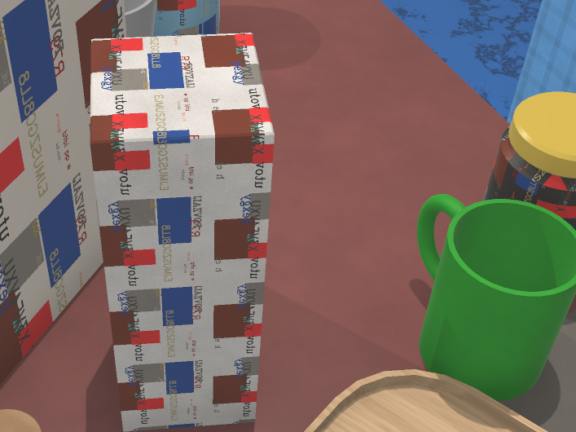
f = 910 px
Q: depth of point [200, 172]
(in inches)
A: 14 inches
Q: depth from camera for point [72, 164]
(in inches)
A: 19 inches
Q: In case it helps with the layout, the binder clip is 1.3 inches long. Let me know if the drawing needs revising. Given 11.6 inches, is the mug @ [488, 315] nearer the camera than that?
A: no
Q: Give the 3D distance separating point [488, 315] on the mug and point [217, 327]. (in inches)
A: 5.4 inches
